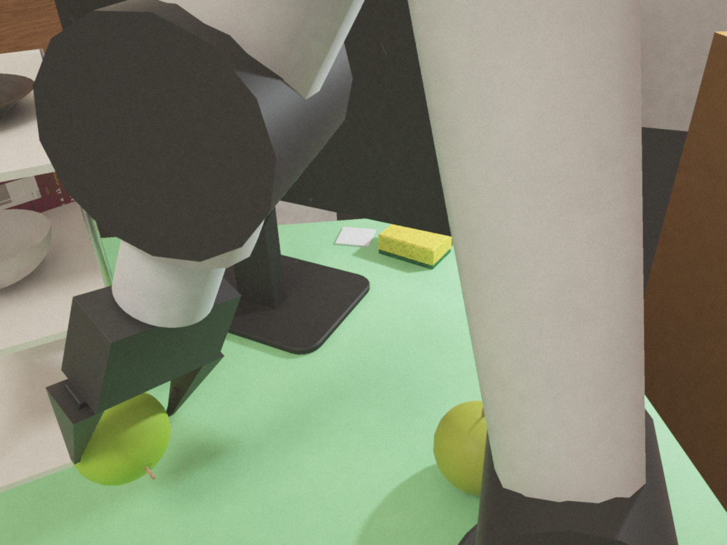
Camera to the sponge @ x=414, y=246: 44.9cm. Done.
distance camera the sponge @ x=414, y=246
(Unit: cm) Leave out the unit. 44.9
